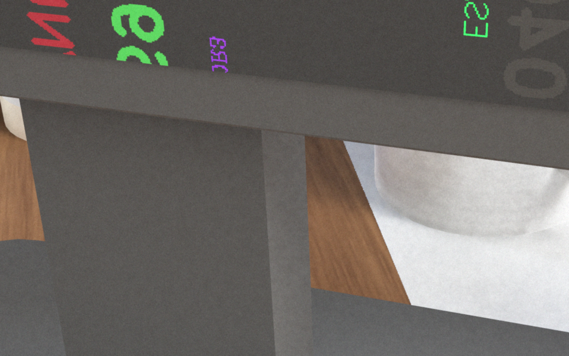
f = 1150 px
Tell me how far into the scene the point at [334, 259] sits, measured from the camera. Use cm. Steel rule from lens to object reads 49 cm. I'll go with the given 49 cm.
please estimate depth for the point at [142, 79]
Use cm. 29 cm.
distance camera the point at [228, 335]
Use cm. That's 34 cm.
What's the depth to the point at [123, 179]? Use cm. That's 32 cm.
